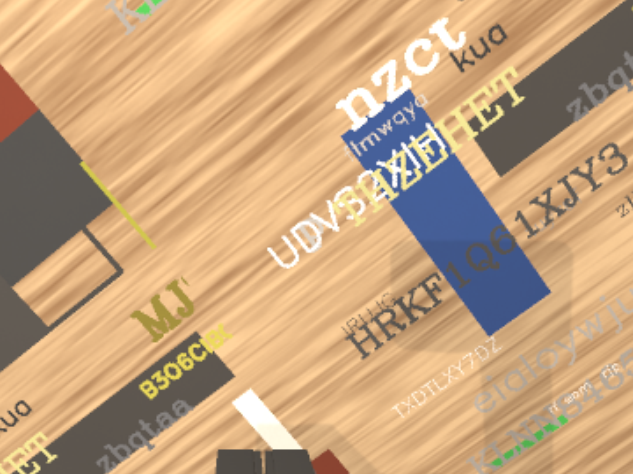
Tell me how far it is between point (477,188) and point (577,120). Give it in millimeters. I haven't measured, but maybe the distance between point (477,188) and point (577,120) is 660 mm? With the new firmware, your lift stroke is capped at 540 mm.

29 mm

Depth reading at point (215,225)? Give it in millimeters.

181 mm

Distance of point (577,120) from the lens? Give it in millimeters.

190 mm

